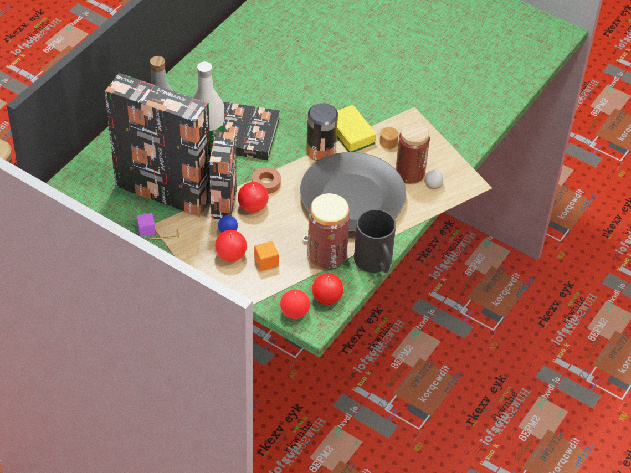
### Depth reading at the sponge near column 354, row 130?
3.24 meters

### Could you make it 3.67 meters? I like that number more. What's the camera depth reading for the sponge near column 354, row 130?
3.24 meters

